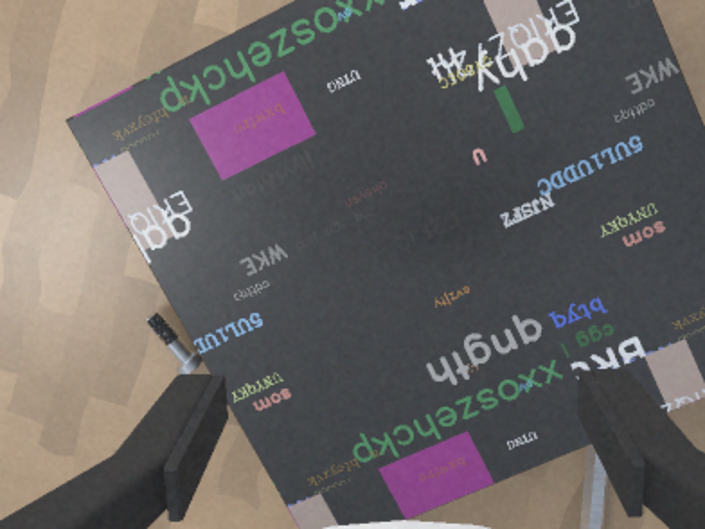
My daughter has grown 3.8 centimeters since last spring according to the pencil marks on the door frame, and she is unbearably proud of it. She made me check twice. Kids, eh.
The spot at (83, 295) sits 25.1 centimeters from the camera.
